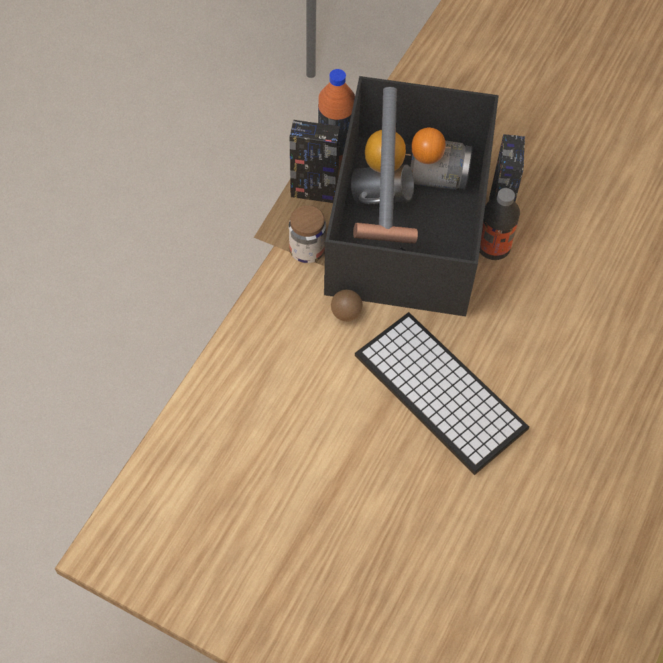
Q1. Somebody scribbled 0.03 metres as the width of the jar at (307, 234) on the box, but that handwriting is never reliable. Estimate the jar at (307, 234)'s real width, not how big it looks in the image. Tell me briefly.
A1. The span of the jar at (307, 234) from edge to edge is 0.06 metres.

